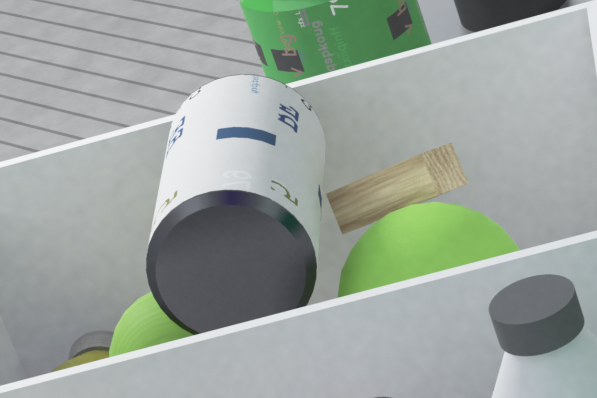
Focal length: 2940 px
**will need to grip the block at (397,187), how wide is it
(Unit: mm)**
17 millimetres.

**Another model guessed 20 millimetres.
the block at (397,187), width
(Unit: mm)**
17 millimetres.

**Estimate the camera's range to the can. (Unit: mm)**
1117 millimetres.

